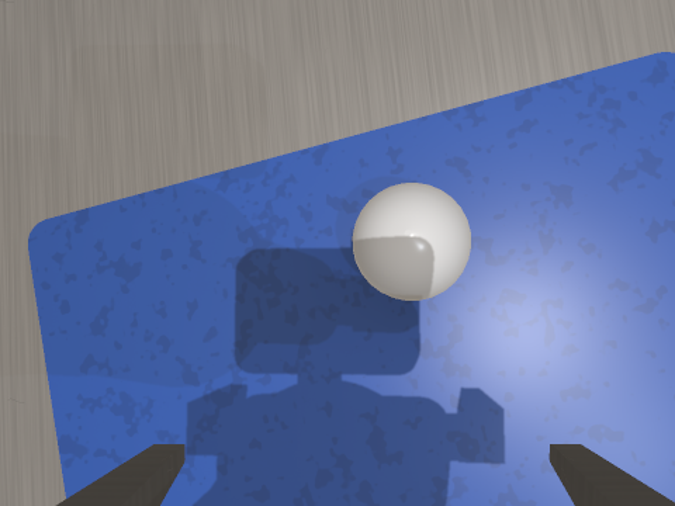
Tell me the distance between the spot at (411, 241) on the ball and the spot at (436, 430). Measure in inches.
Around 3.2 inches.
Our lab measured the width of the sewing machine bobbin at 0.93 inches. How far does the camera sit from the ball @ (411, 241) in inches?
Around 7.3 inches.
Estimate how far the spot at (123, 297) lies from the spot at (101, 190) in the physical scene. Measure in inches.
Around 1.9 inches.
